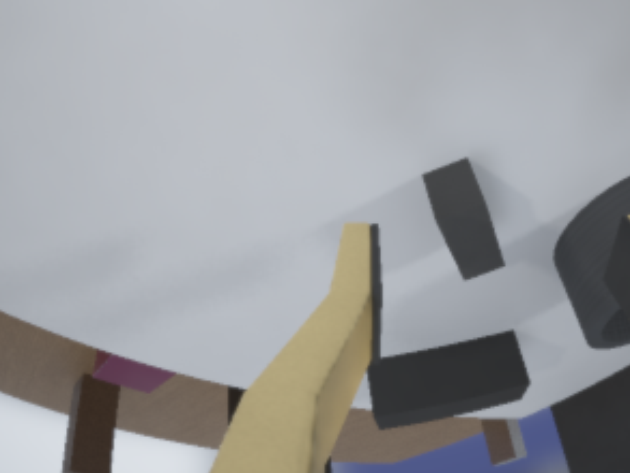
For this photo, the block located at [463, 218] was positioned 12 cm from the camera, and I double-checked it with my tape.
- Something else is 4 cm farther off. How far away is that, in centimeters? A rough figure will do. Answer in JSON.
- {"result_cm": 16}
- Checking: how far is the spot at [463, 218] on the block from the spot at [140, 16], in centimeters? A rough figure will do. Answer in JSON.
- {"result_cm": 9}
